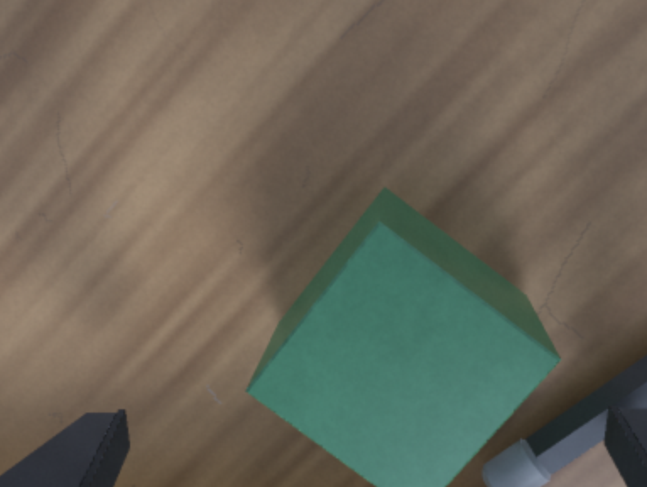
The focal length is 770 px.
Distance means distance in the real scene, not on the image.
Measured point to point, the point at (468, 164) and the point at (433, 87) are 13 mm apart.
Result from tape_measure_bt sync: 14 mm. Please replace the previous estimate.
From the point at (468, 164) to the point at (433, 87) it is 14 mm.
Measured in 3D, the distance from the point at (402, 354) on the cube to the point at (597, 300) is 45 mm.
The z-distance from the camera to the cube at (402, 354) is 103 mm.
